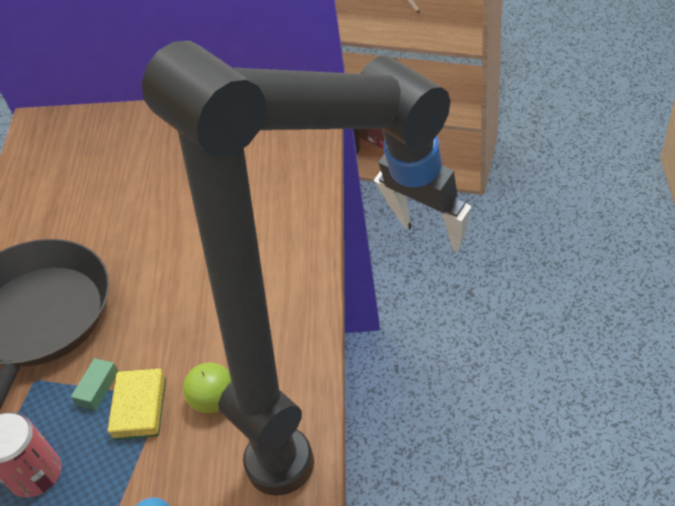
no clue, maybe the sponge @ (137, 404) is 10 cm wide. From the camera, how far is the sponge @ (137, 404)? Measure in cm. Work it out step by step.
Physical size ~ 7.3 cm
Edge pixels: (112, 401), (162, 407)
Size in the image = sqrt((162 - 112)**2 + (407 - 401)**2) = 50 px
Focal length ~ 880 px
Depth = focal length * physical size / size in the image = 880 * 7.3 / 50 = 128.5 cm
